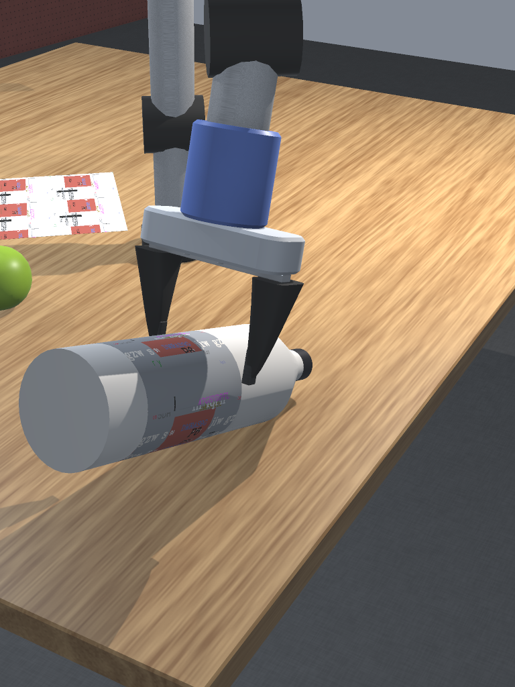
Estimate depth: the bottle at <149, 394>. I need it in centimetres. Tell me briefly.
73.9 cm, roughly.
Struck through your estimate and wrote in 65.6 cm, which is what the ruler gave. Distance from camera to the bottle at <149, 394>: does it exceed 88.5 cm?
Nope.
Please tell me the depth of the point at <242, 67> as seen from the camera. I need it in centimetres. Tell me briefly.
69.1 cm.
